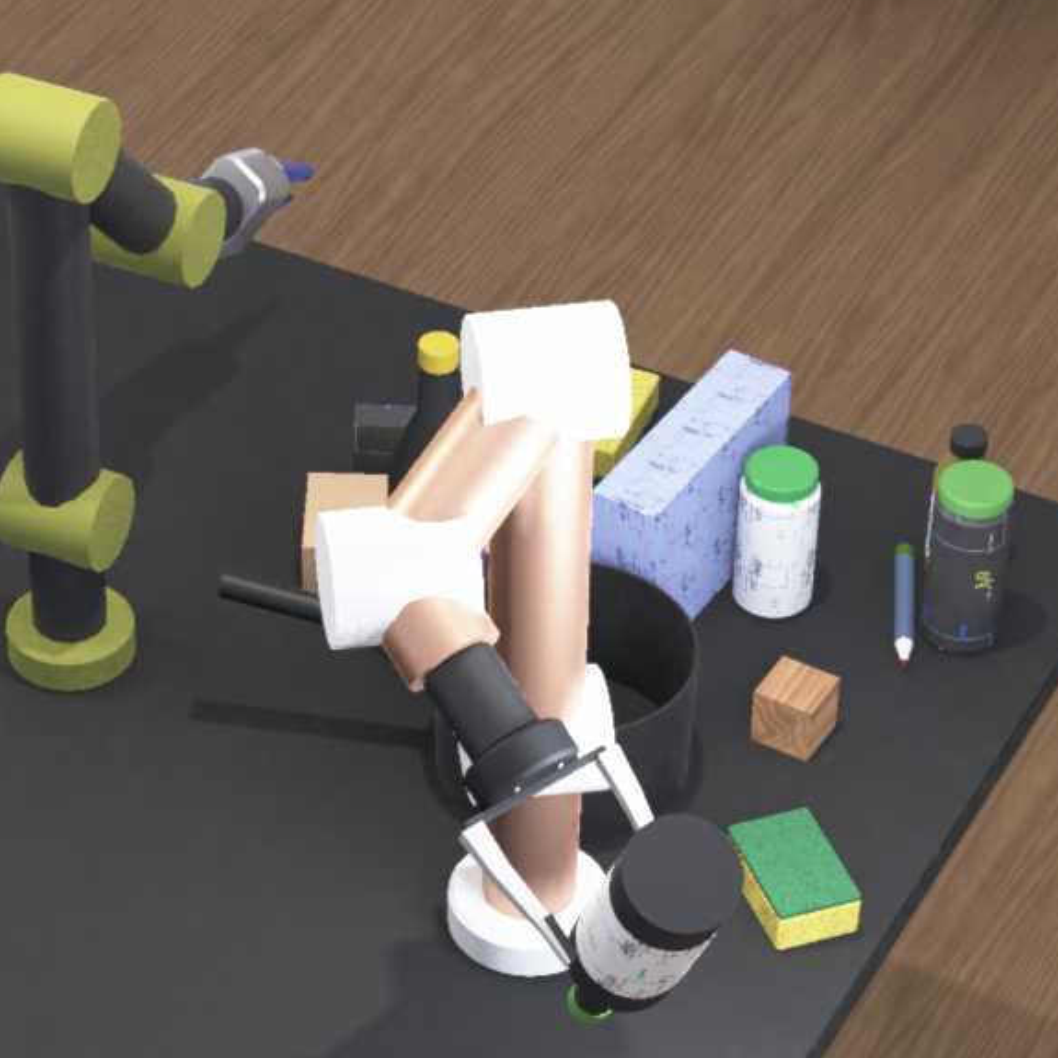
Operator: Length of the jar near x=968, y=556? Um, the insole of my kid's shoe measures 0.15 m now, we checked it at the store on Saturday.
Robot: Roughly 0.16 m at its longest.
